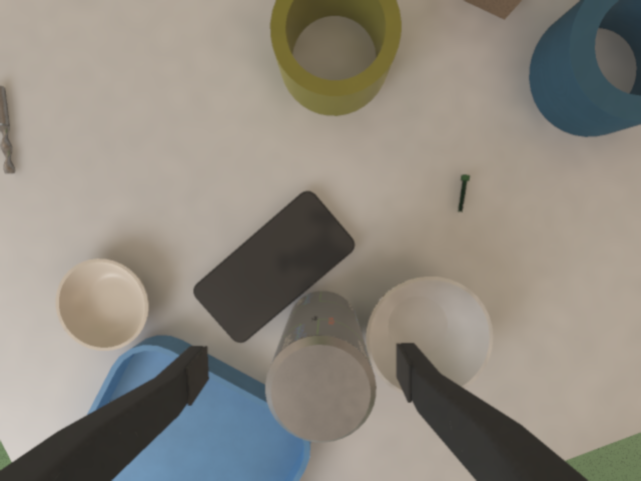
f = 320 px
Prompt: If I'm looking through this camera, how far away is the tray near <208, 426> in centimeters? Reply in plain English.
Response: The depth of the tray near <208, 426> is 31.3 cm.

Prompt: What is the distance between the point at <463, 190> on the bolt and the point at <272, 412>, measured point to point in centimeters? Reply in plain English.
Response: Straight-line distance, the point at <463, 190> on the bolt to the point at <272, 412>: 23.8 cm.

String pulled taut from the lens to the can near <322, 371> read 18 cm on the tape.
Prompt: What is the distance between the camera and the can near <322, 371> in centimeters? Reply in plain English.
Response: The distance between the lens and the can near <322, 371> is 18 cm.

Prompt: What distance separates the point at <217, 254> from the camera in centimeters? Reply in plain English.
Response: The point at <217, 254> has a depth from the camera of 29.7 cm.

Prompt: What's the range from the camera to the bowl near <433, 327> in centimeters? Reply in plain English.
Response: The bowl near <433, 327> sits 29.4 cm from the camera.

